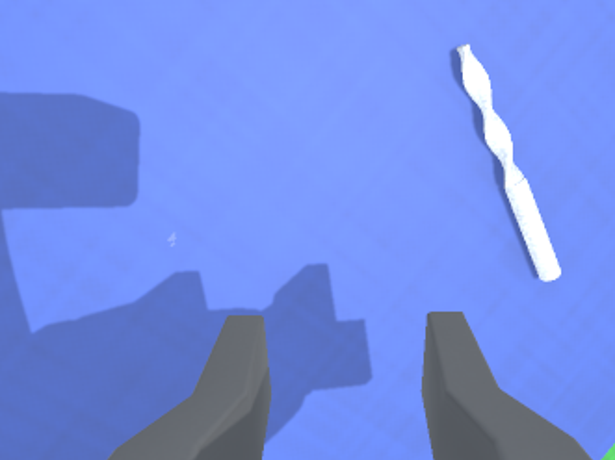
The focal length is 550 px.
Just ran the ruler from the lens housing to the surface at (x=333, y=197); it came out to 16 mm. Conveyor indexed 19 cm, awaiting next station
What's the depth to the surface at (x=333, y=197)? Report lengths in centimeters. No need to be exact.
About 16 cm, going by the photo. Is 16 mm a typo?
